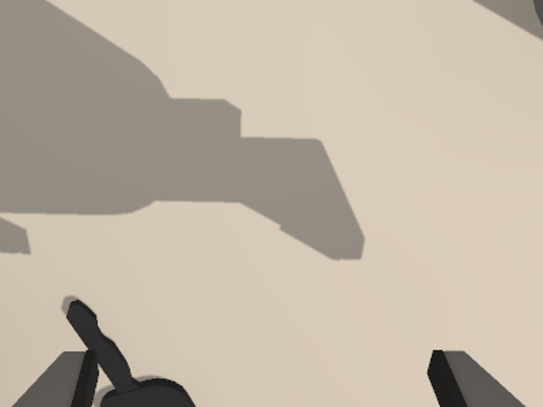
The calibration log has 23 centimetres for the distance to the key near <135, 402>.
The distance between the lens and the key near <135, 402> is 23 centimetres.
